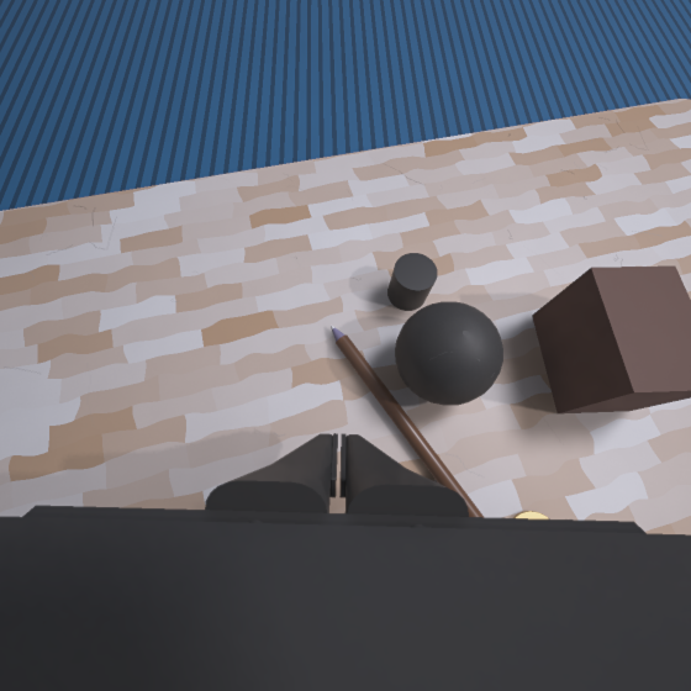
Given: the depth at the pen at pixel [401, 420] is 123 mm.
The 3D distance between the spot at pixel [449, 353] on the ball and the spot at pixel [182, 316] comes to 106 mm.
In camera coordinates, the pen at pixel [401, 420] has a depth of 123 mm.
